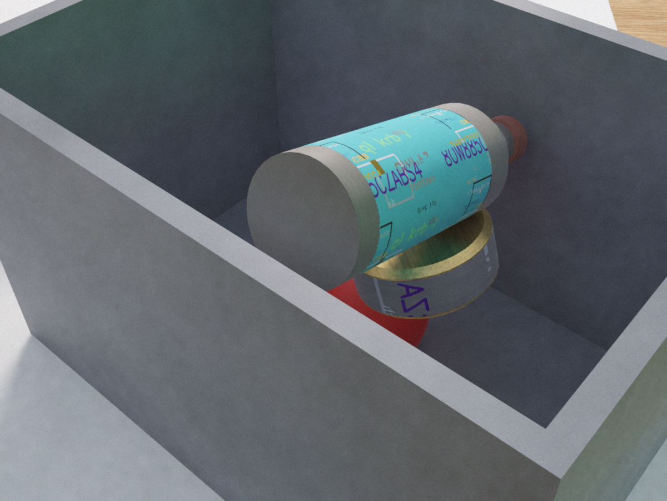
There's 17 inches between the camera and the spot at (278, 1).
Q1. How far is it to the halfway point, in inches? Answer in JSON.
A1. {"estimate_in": 8.5}

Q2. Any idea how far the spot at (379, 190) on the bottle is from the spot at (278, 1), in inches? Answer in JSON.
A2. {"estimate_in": 8.5}

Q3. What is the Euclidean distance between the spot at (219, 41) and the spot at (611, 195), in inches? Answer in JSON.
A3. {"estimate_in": 8.3}

